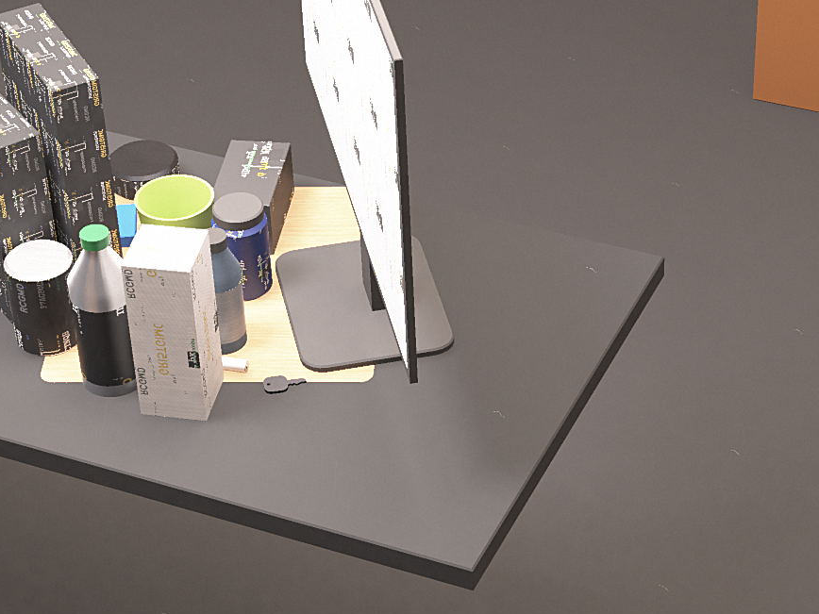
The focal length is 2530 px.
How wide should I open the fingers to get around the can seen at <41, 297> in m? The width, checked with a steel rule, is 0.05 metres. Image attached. 0.05 metres
